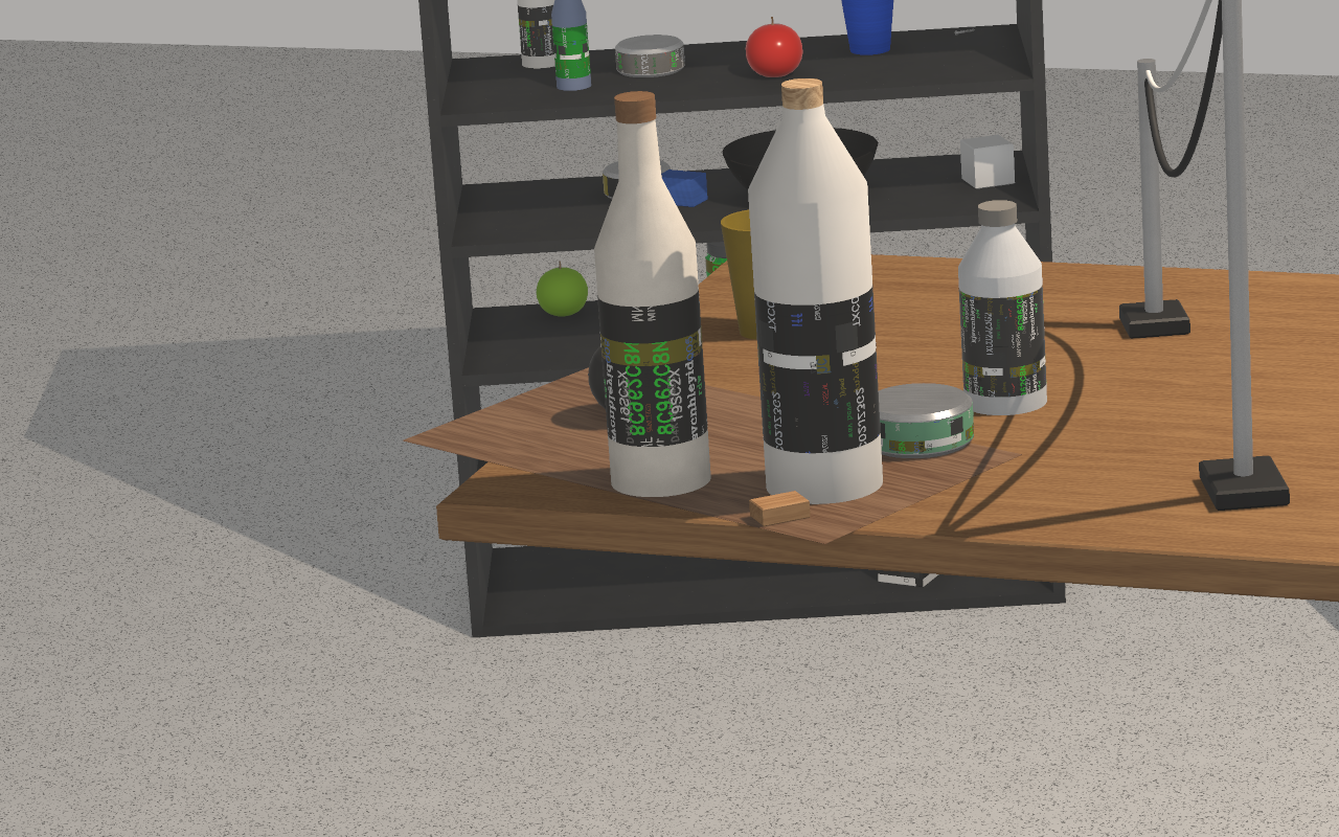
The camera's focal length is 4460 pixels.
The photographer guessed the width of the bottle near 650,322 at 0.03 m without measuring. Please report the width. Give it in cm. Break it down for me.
Depth ~ 332.8 cm
Edge pixels: (597, 297), (697, 290)
Span in the image = sqrt((697 - 597)**2 + (297 - 290)**2) = 100 px
Real span = depth * span in the image / focal length = 332.8 * 100 / 4460 = 7.5 cm
